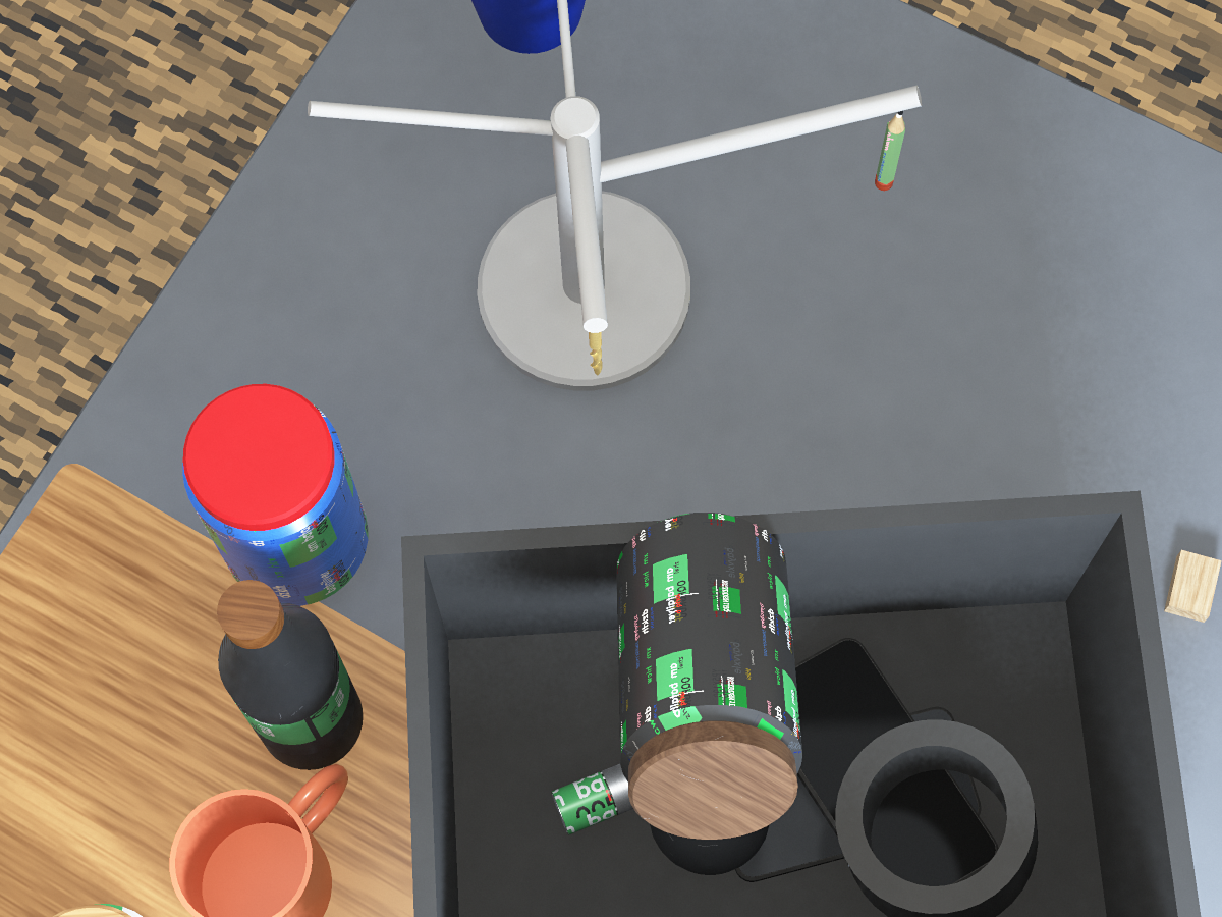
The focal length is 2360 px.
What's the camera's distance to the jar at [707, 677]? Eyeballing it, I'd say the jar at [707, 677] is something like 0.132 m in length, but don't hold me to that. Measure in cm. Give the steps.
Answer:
True span: about 16.1 cm
Edge pixels: (704, 512), (713, 838)
Span in pixels = sqrt((713 - 704)^2 + (838 - 512)^2) = 326 px
Distance from the camera = focal length * true span / span in pixels = 2360 * 16.1 / 326 = 116.6 cm
